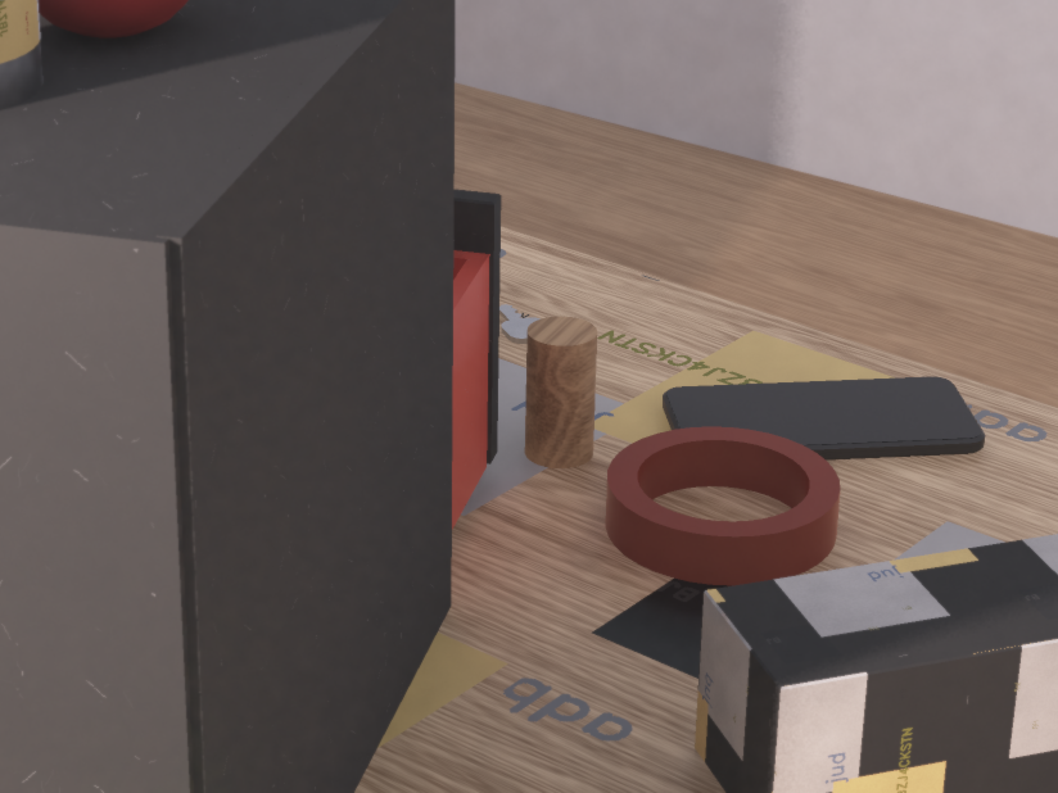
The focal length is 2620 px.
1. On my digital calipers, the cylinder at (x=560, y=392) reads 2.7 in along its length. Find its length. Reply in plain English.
It's 2.7 in.
